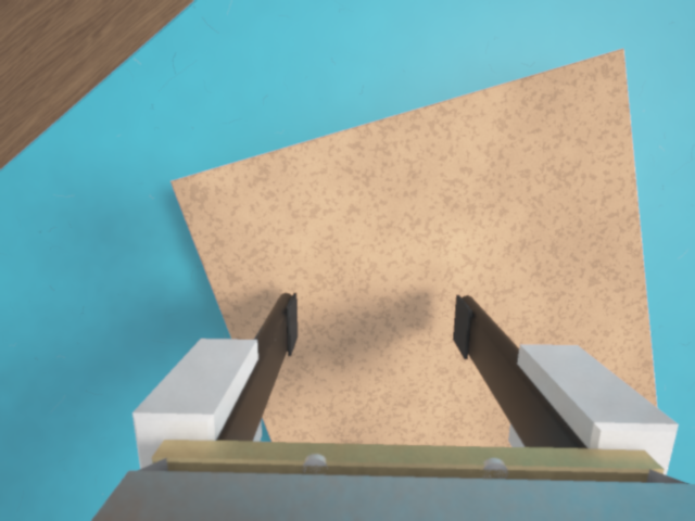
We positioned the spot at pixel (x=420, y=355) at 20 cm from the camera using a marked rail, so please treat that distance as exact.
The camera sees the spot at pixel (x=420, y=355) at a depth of 20 cm.
